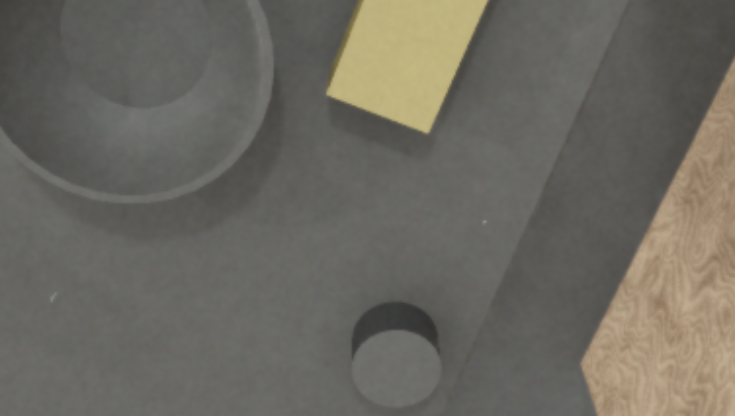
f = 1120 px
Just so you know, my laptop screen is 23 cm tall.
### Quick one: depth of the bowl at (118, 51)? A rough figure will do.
Around 38 cm.

